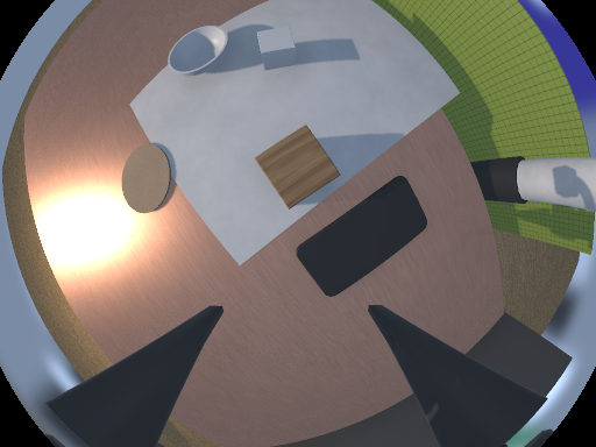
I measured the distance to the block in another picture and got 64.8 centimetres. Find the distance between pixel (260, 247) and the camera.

23.1 centimetres

